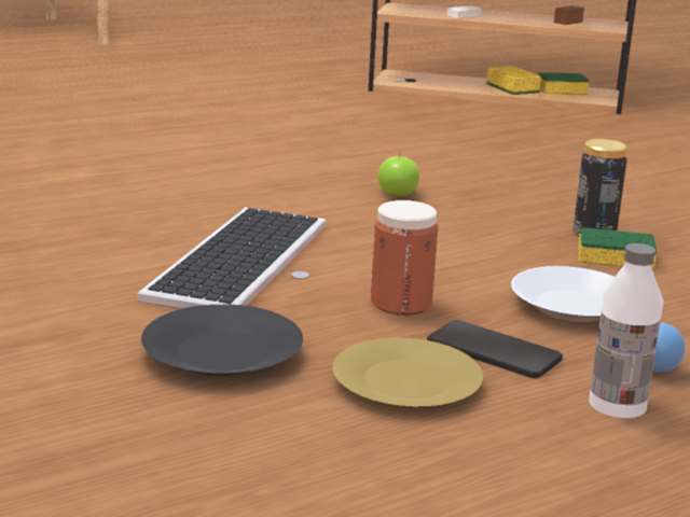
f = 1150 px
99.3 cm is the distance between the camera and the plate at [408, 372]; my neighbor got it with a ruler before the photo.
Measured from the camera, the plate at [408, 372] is 99.3 cm away.
